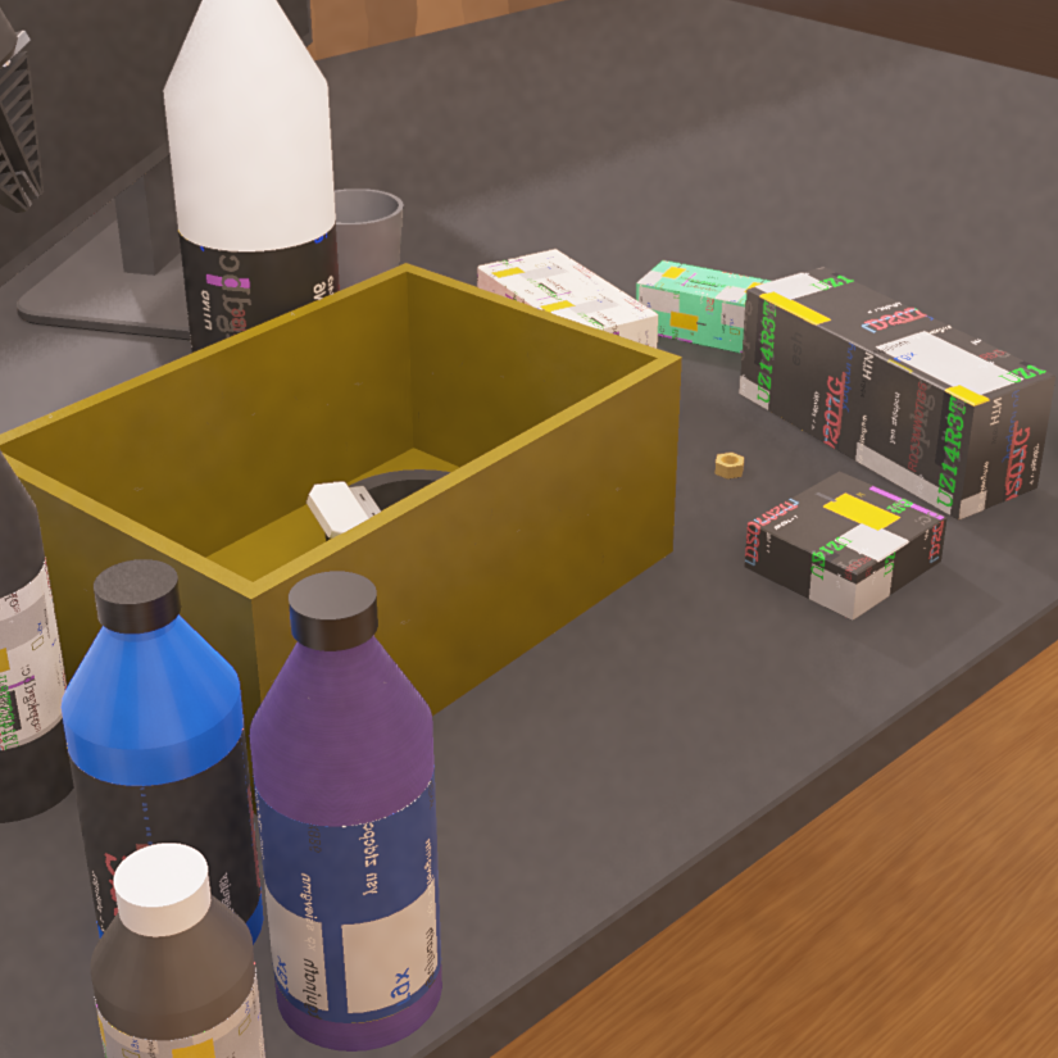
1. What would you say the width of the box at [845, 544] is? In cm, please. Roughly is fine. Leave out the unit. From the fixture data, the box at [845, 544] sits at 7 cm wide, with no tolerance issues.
7
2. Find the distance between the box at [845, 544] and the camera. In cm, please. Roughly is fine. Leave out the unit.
74
